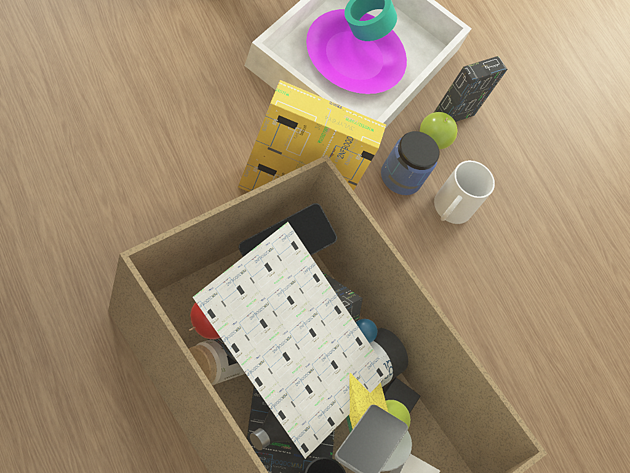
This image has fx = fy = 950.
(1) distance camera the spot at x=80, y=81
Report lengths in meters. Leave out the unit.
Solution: 1.81
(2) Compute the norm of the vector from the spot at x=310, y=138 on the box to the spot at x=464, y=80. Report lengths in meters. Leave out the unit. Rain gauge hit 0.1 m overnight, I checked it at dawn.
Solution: 0.43
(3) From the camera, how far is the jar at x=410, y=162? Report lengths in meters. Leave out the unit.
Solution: 1.8
